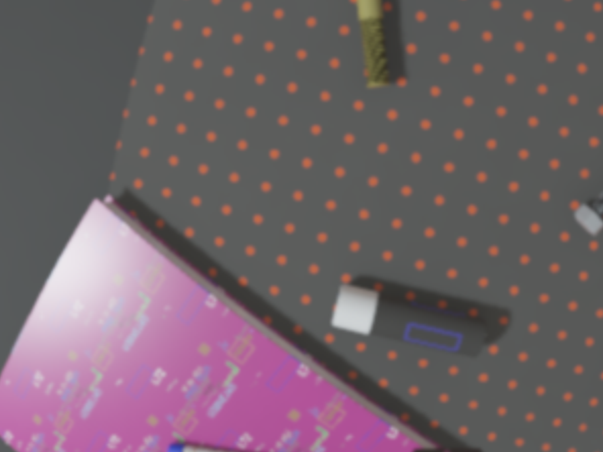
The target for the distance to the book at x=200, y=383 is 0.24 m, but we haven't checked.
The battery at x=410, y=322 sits 0.239 m from the camera.
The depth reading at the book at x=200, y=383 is 0.264 m.
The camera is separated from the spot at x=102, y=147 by 0.266 m.
